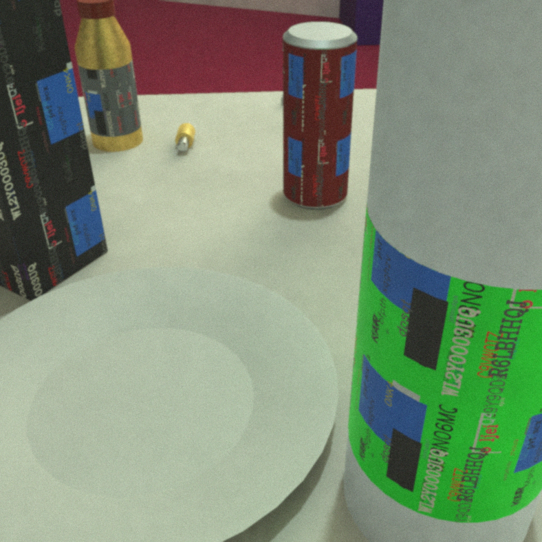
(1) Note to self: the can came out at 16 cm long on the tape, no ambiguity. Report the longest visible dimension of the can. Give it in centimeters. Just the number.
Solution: 16
